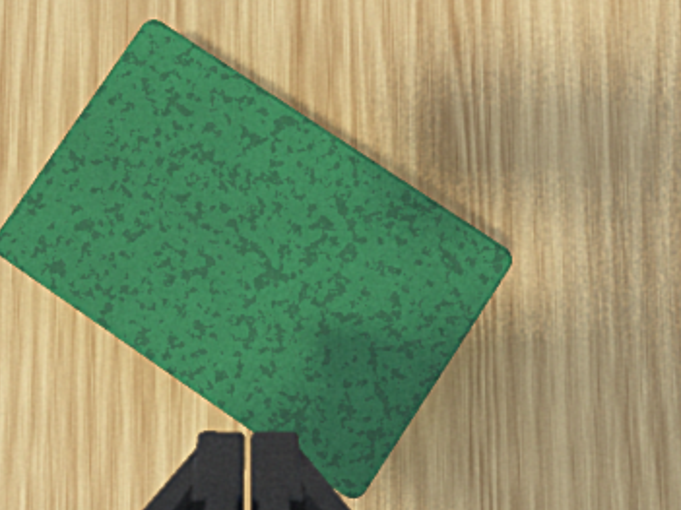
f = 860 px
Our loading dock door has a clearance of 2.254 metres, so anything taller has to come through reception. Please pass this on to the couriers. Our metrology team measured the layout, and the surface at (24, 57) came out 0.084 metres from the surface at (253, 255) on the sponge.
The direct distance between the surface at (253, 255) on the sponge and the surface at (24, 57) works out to 0.084 metres.
